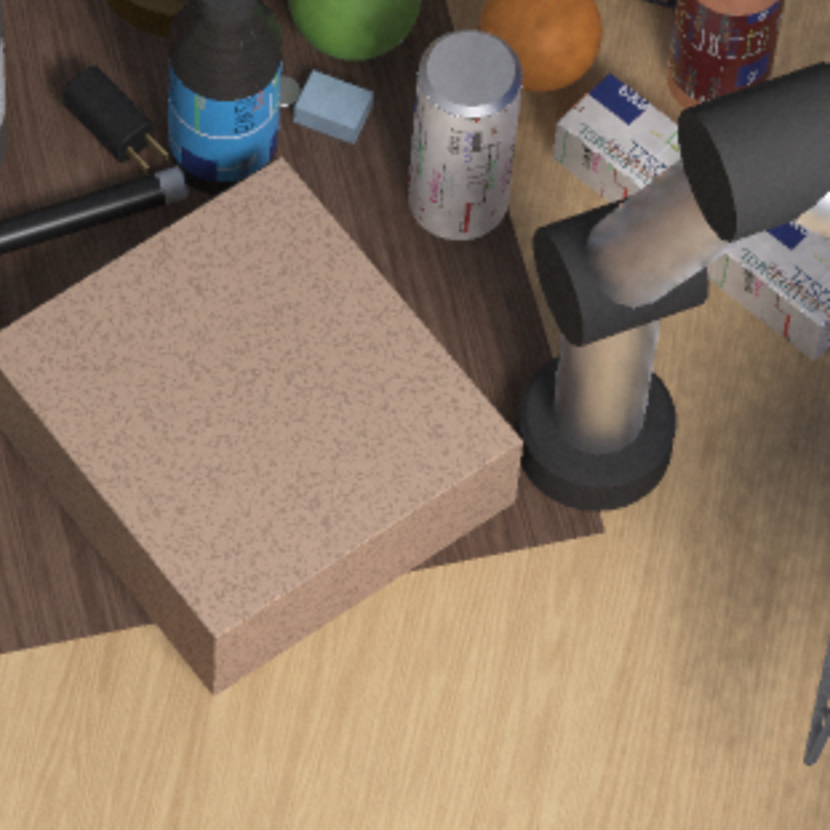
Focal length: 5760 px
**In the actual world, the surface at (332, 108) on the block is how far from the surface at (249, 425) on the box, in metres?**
0.23 m

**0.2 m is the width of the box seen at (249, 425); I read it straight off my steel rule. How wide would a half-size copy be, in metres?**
0.1 m

